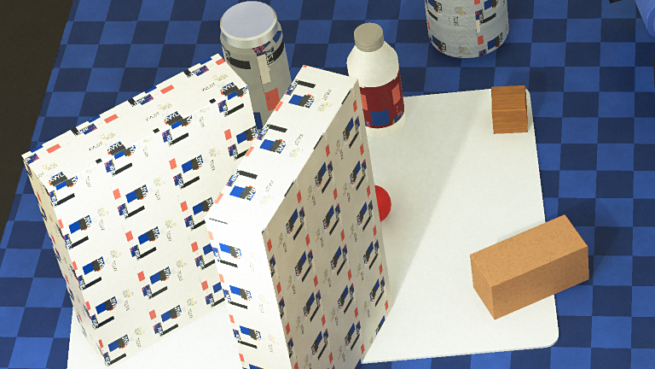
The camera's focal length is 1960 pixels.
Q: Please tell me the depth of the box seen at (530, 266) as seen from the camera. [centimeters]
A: 187
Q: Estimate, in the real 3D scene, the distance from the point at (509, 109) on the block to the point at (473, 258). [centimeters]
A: 22
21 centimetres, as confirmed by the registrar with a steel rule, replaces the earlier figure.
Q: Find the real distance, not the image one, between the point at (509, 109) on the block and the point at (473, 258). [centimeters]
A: 21
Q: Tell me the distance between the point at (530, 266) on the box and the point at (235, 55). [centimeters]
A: 37
